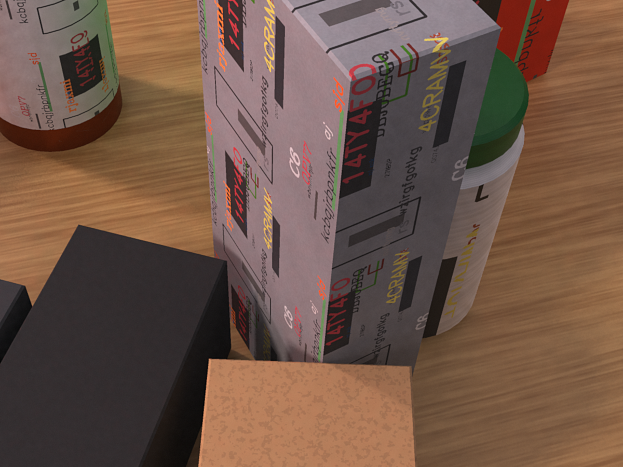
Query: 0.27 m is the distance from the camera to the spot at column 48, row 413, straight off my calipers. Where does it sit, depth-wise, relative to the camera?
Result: The depth of the spot at column 48, row 413 is 0.27 m.
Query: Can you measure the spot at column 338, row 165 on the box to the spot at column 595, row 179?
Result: Going straight from the spot at column 338, row 165 on the box to the spot at column 595, row 179 covers 0.241 m.
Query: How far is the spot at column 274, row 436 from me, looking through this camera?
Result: The camera sees the spot at column 274, row 436 at a depth of 0.257 m.
